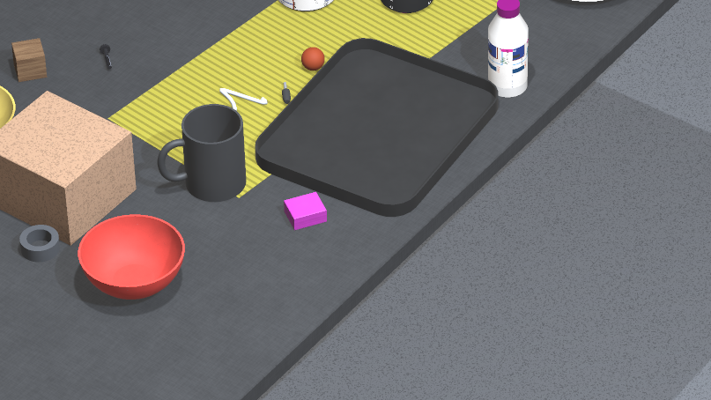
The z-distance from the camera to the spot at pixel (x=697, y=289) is 19ft.
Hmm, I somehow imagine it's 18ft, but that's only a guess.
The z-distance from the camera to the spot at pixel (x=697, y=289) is 19ft.
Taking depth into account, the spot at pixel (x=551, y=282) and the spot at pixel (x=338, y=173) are 4ft apart.
